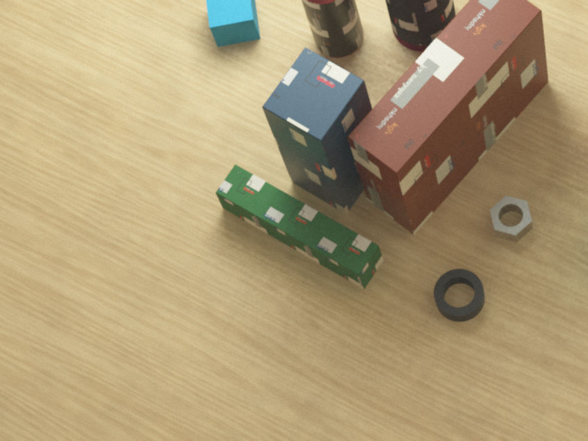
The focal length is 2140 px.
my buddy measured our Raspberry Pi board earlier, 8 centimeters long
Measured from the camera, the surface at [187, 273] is 221 centimeters away.
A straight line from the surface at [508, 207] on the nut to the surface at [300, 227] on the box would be 21 centimeters long.
